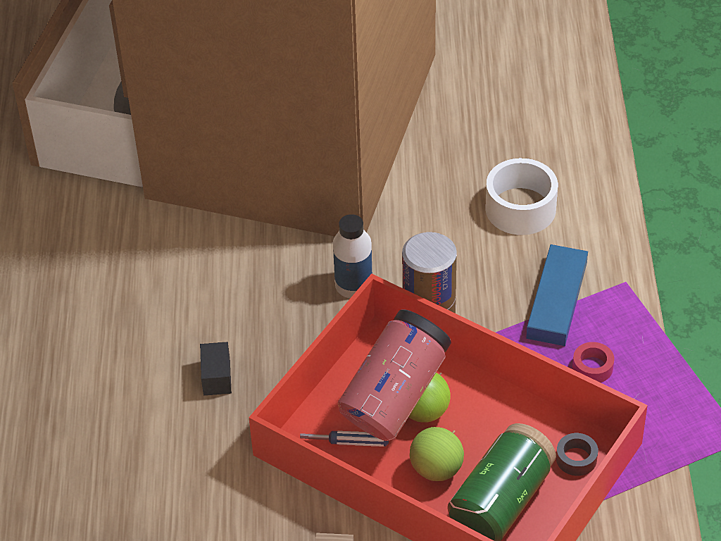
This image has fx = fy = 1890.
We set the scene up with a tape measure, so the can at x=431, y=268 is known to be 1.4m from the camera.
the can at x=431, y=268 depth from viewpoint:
1.4m.
